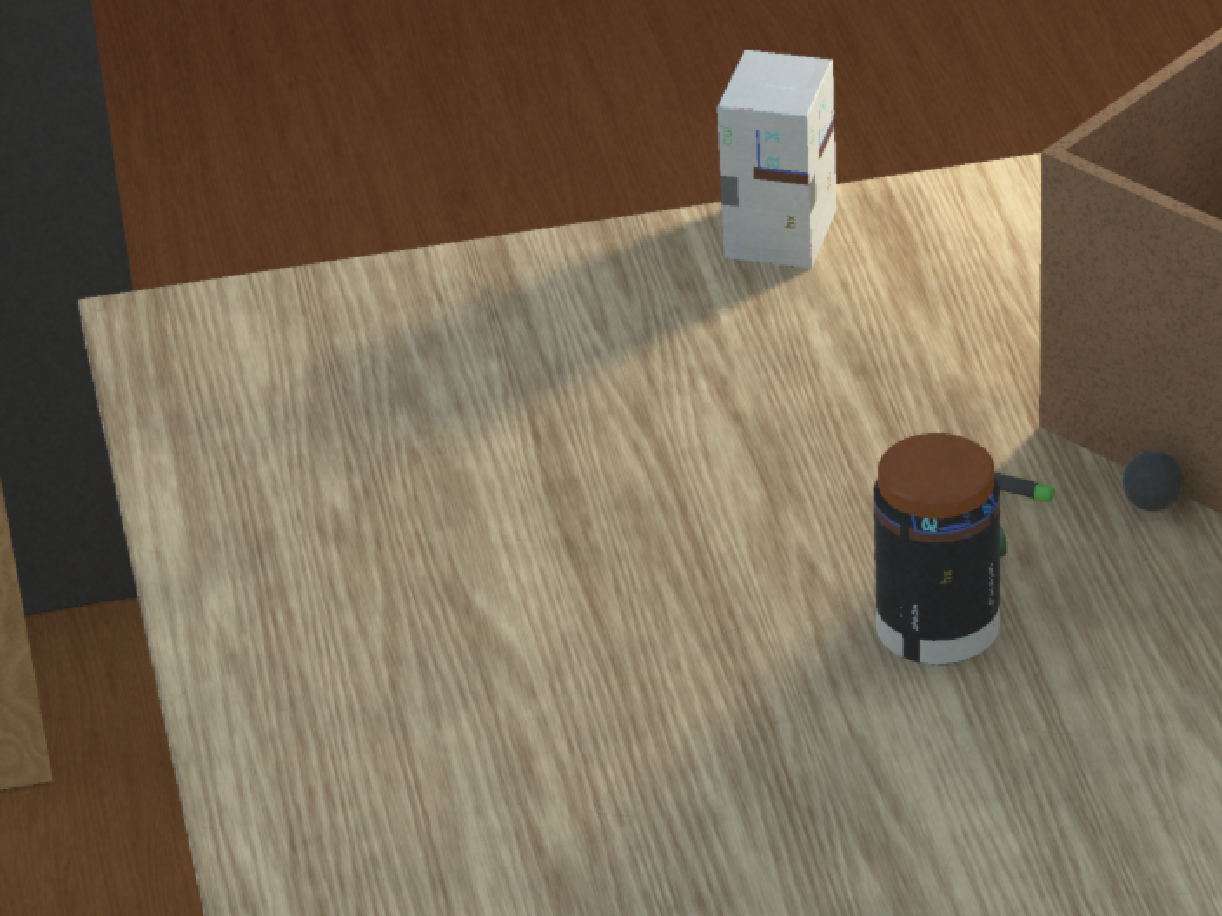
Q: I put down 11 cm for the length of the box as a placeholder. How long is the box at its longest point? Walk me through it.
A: Distance ≈ 316.0 cm
Endpoints: (777, 54), (777, 263)
Span in pixels = 263 - 54 = 209 px
Focal length ≈ 4520 px
Actual span = distance · span in pixels / focal length = 316.0 · 209 / 4520 = 14.6 cm
